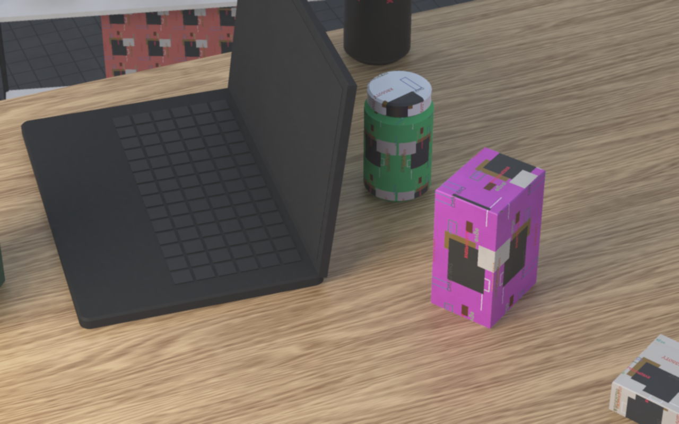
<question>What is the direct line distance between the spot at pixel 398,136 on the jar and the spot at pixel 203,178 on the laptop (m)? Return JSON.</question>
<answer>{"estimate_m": 0.19}</answer>
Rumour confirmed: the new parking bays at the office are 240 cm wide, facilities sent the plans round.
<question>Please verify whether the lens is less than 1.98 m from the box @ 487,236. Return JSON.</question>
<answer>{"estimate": true}</answer>
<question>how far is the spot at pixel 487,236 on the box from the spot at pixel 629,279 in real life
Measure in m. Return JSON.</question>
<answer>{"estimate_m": 0.17}</answer>
